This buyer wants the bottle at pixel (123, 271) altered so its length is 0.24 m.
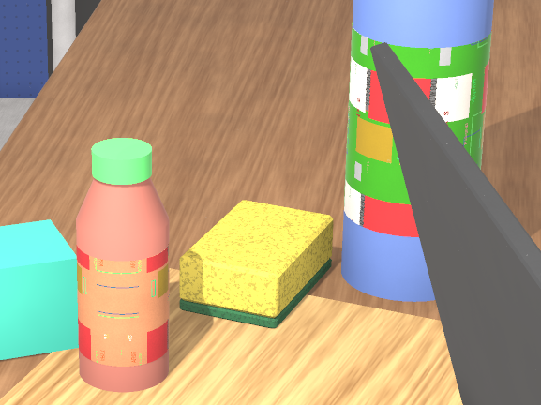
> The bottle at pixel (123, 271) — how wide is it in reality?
0.046 m
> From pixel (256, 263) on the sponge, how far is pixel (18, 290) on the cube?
0.135 m
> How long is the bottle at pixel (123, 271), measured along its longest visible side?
0.13 m
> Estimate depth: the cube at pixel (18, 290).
0.983 m
